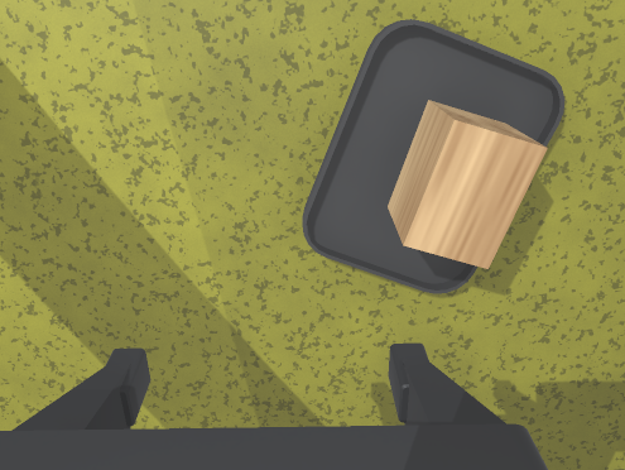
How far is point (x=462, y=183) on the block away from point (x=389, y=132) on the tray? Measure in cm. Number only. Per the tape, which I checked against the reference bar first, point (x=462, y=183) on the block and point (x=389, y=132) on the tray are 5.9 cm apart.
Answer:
5.9
